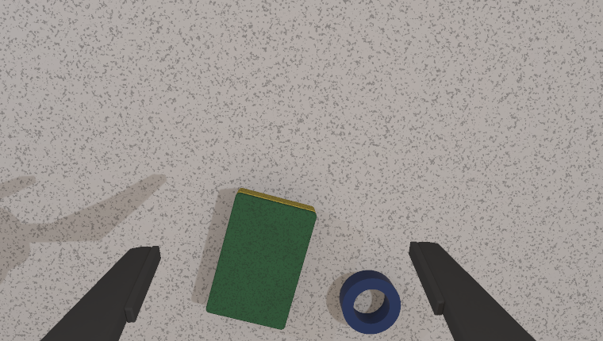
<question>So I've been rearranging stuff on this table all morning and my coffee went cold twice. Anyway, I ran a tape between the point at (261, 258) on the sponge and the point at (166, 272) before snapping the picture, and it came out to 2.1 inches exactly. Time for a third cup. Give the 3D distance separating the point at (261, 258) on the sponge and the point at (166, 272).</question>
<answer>2.1 inches.</answer>
